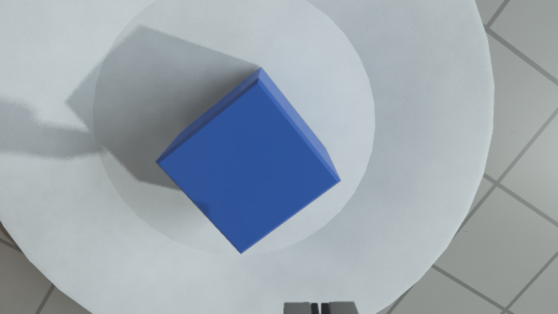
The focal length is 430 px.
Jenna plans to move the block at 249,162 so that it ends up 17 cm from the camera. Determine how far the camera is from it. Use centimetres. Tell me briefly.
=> The camera depth at the block at 249,162 is 16 cm.
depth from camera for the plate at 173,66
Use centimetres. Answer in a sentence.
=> The range from the camera to the plate at 173,66 is 19.9 cm.
